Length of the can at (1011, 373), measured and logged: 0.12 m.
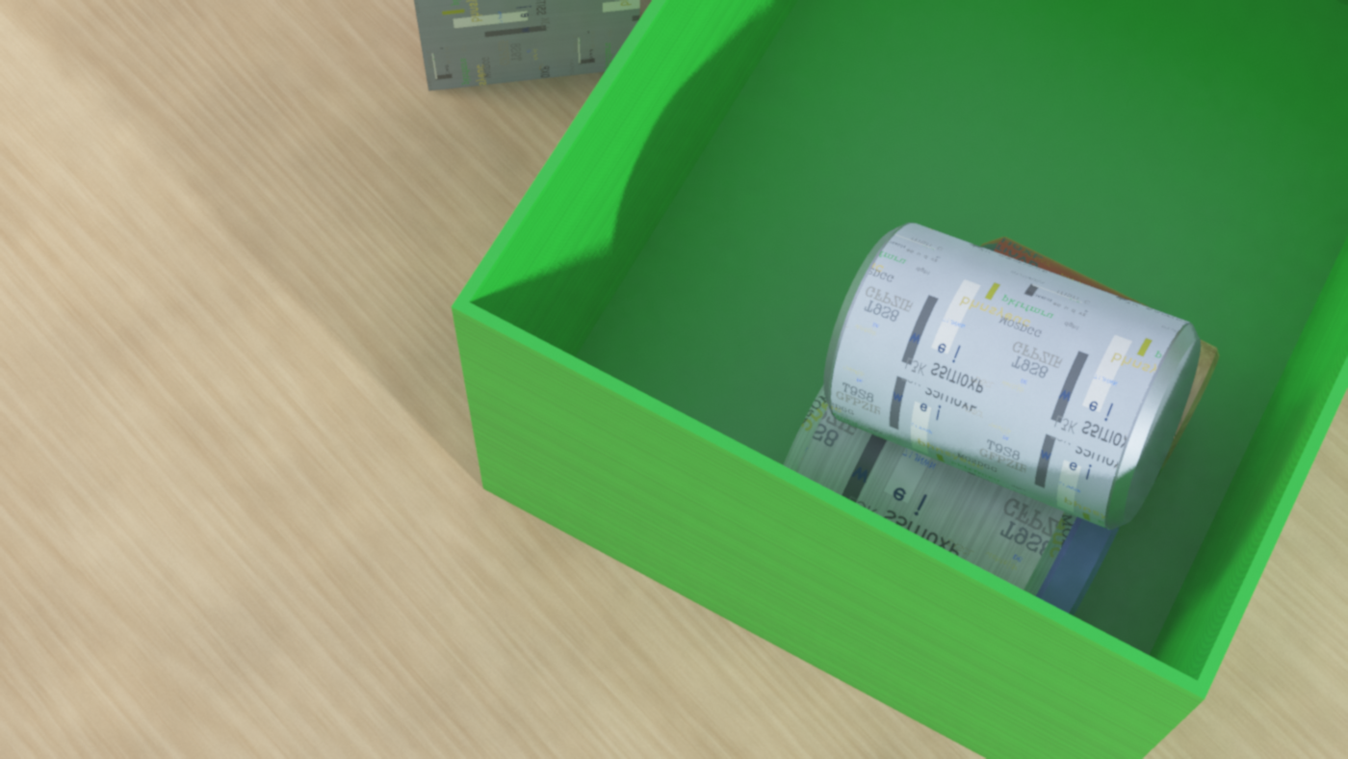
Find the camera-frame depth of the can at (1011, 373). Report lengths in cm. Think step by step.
Real size = 12.0 cm (your figure)
Edge pixels: (844, 303), (1173, 435)
Size in the image = √((1173 - 844)² + (435 - 303)²) = 354 px
Focal length ≈ 2090 px
Distance = focal length · real size / size in the image = 2090 · 12.0 / 354 = 70.8 cm
